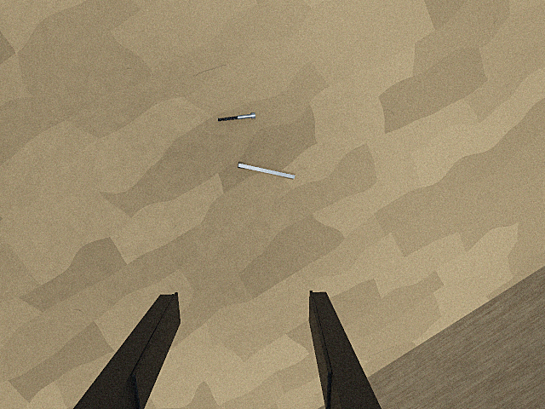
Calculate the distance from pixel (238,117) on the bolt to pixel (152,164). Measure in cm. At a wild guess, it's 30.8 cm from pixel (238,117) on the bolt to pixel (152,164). 7.3
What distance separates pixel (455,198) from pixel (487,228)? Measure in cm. 4.8
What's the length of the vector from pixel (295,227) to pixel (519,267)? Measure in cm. 22.7
